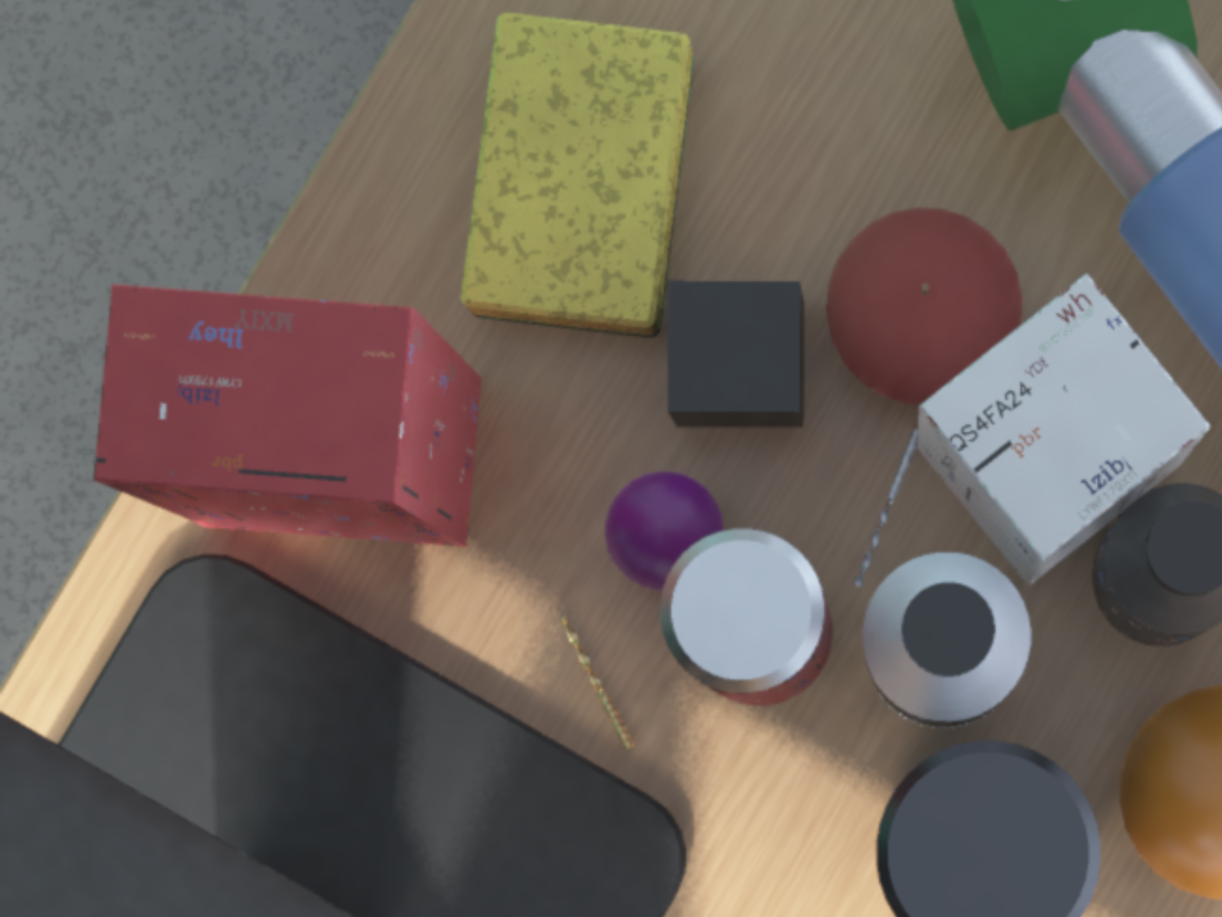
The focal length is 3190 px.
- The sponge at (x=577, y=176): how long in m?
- 0.11 m.
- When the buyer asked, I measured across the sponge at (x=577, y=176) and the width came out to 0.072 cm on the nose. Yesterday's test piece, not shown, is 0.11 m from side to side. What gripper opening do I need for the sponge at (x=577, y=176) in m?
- I think there's been a mix-up: it looks like 0.072 m, not 0.072 cm.
